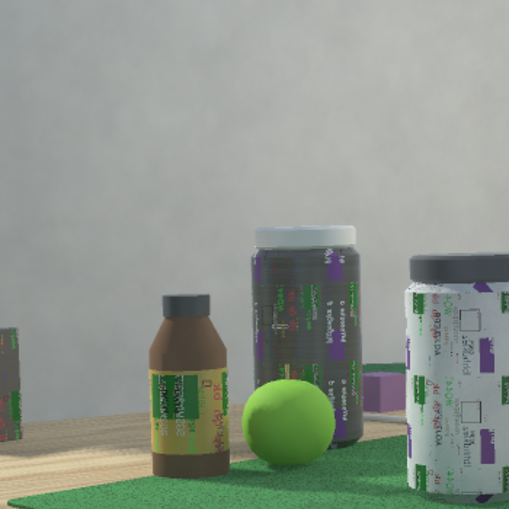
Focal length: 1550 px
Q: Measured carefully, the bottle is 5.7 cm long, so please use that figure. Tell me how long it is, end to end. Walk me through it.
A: Real size = 5.7 cm, as given
Answer: 5.7 cm
